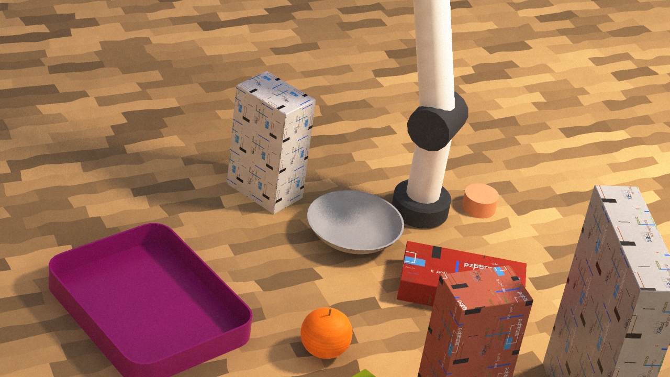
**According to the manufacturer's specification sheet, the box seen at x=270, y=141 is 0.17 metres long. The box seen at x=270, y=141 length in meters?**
0.17 metres.

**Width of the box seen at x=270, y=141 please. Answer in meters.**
0.1 metres.

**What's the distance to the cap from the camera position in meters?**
1.83 metres.

